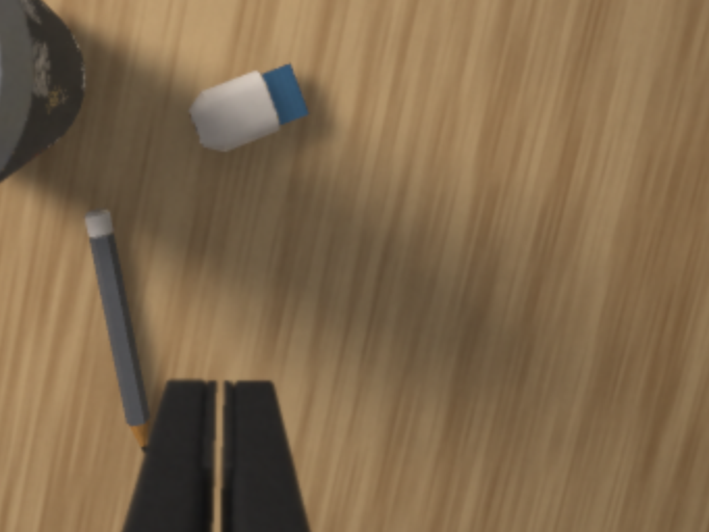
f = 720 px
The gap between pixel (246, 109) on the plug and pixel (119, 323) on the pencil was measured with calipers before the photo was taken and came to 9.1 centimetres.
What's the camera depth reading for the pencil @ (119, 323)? 26 centimetres
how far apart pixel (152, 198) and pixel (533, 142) 15.3 centimetres
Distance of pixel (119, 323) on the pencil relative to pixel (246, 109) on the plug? 9.1 centimetres
